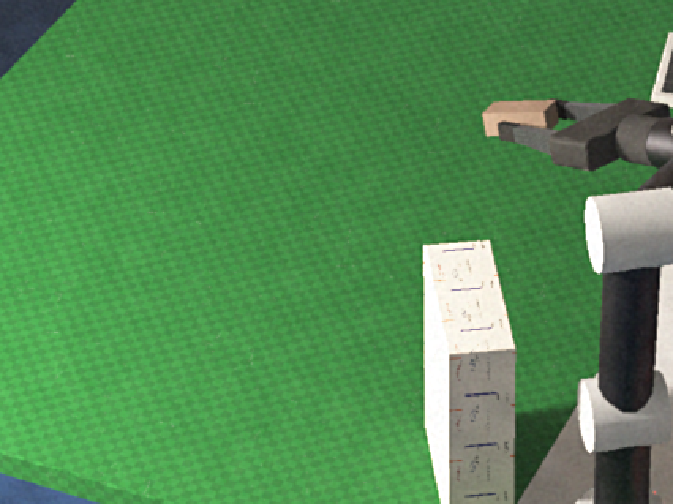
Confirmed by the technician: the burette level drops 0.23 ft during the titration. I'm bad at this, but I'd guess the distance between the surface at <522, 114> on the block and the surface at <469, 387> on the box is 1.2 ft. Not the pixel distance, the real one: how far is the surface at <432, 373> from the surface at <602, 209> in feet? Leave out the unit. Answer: 1.2
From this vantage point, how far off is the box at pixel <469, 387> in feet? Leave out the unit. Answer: 11.4
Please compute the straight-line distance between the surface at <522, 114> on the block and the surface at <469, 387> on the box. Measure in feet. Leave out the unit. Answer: 1.4
